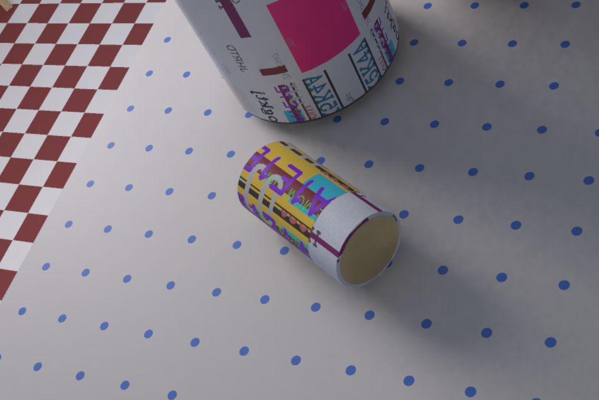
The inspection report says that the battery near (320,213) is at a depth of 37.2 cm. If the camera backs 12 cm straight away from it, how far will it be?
49.2 cm

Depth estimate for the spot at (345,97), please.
43.5 cm

